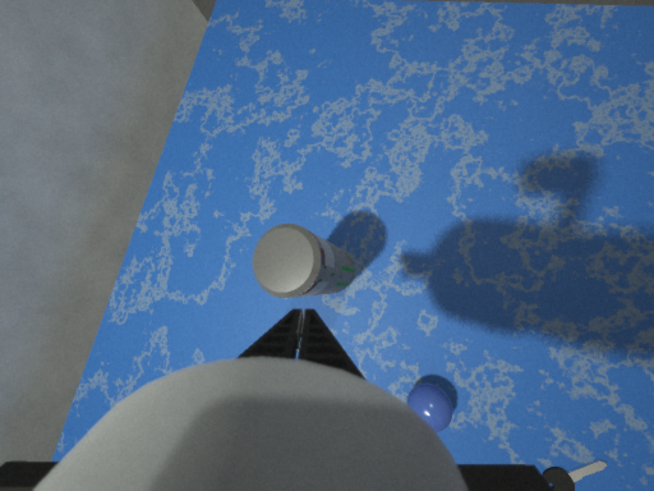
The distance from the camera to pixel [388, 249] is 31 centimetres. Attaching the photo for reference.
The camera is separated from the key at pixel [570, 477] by 24 centimetres.
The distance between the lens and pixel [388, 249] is 31 centimetres.
